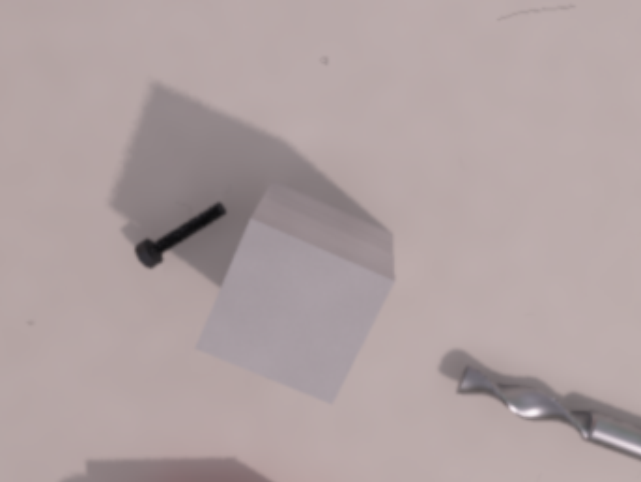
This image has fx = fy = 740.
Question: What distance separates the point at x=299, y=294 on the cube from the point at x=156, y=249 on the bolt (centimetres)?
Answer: 6.3 cm

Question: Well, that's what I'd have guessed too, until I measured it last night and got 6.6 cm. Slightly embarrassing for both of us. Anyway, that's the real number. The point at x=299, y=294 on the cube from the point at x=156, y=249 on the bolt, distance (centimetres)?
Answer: 6.6 cm

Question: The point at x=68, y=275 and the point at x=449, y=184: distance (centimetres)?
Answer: 14 cm

